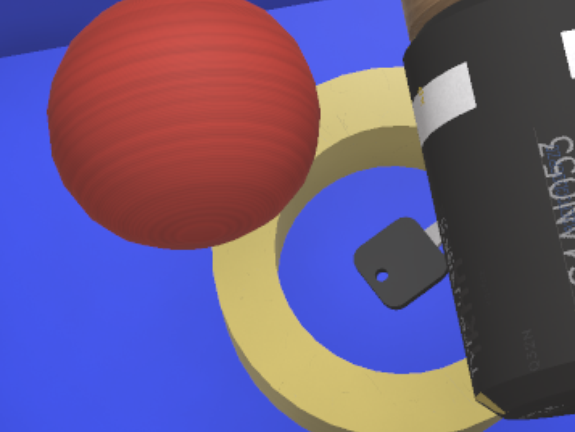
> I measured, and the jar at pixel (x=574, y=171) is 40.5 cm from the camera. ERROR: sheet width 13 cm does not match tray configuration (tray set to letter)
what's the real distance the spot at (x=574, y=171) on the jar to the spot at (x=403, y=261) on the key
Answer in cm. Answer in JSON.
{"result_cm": 8.2}
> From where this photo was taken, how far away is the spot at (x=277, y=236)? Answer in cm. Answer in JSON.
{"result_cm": 49.2}
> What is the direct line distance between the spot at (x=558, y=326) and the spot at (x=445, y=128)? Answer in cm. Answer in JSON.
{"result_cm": 5.9}
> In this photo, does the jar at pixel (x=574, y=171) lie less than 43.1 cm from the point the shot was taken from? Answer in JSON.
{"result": true}
